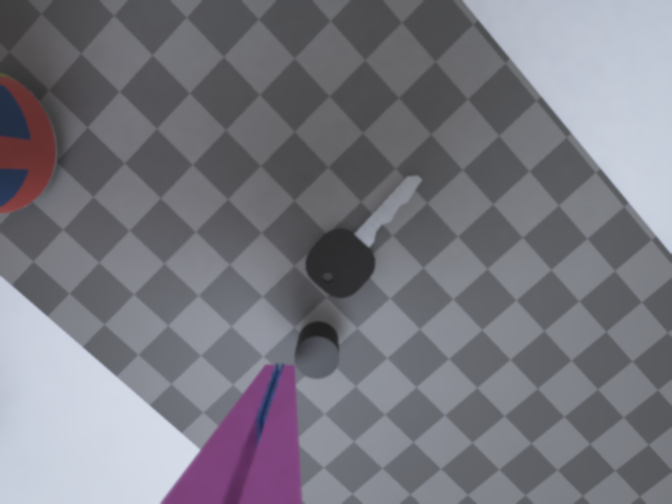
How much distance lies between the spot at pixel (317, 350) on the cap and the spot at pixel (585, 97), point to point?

14.1 cm

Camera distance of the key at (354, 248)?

15.8 cm

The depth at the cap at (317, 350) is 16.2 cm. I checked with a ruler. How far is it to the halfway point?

8.1 cm

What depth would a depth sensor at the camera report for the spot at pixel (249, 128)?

16.4 cm

